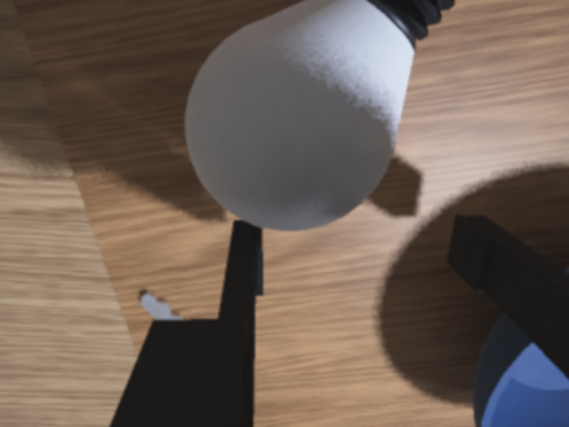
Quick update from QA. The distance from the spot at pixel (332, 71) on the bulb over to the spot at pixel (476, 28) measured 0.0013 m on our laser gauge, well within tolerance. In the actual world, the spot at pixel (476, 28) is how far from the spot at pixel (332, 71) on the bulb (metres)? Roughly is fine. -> That 0.0013 m doesn't fit this picture. I'd estimate 0.08 m.
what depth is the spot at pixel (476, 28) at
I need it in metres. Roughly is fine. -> I'd estimate 0.12 m.
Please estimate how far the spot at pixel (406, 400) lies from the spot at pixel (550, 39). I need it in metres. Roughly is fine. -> It comes to 0.16 m.
